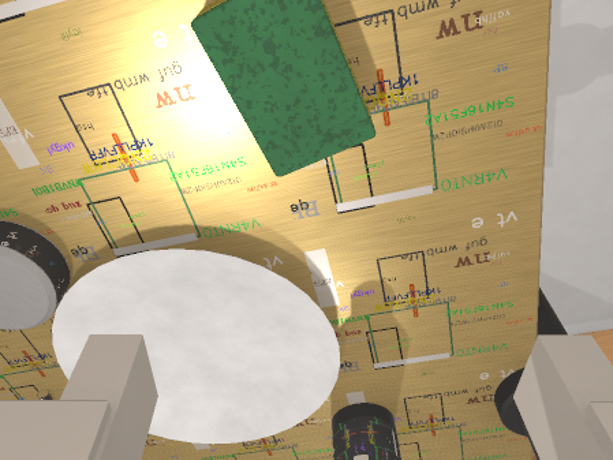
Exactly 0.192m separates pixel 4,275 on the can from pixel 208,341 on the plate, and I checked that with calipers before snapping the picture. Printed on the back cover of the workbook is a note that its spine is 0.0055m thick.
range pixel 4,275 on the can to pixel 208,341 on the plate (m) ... 0.192
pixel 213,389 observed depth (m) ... 0.532
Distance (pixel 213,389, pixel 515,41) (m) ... 0.434
